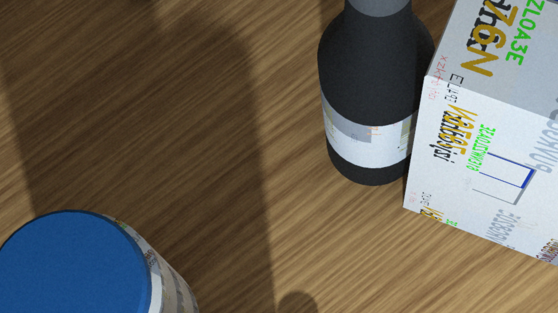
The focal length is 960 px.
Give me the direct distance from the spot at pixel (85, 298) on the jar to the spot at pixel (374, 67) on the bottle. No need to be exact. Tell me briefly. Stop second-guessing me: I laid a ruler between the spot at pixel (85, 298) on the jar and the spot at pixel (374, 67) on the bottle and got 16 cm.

I get 16 cm.

